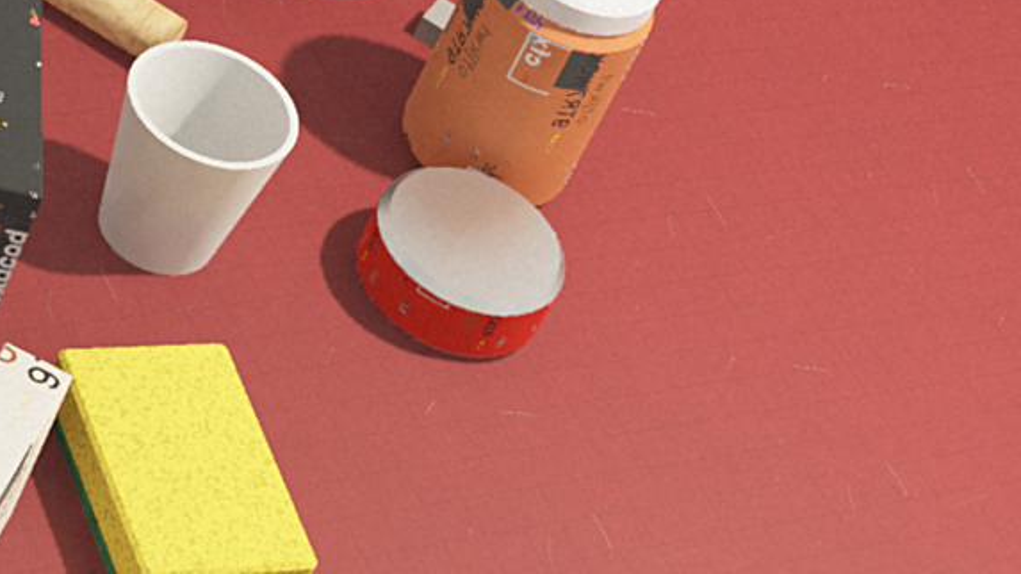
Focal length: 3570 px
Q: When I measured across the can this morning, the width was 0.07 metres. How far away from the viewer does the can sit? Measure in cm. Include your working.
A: Actual size ≈ 7.0 cm (as stated)
Edge pixels: (370, 218), (549, 307)
Apparent size = √((549 − 370)² + (307 − 218)²) = 200 px
Distance from the camera = focal length × actual size ÷ apparent size = 3570 × 7.0 ÷ 200 = 125.0 cm
